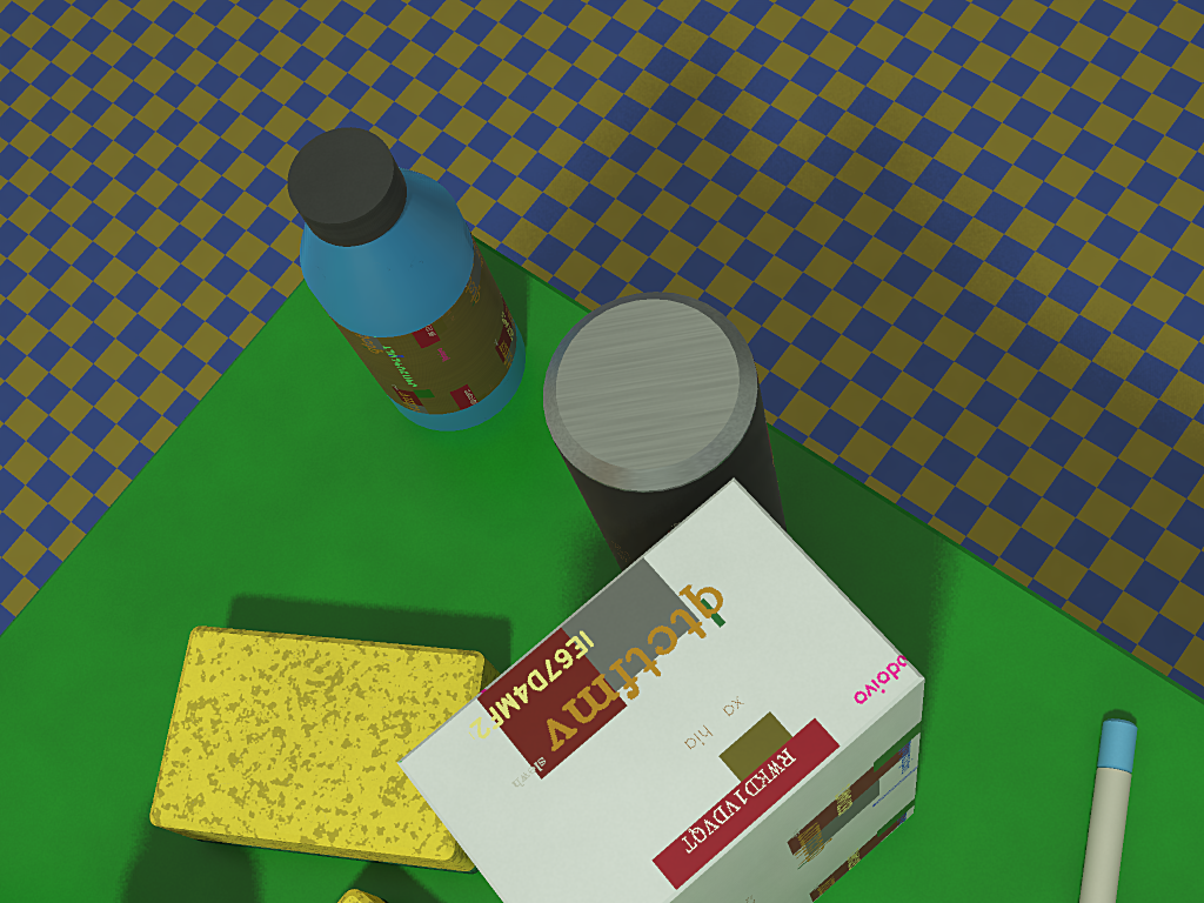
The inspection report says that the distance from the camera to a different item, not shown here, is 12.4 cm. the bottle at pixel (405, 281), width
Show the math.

Depth ~ 47.3 cm
Opposite edges: (329, 315), (474, 240)
Size in pixels = sqrt((474 - 329)**2 + (315 - 240)**2) = 163 px
Focal length ~ 1620 px
Real size = depth * size in pixels / focal length = 47.3 * 163 / 1620 = 4.8 cm
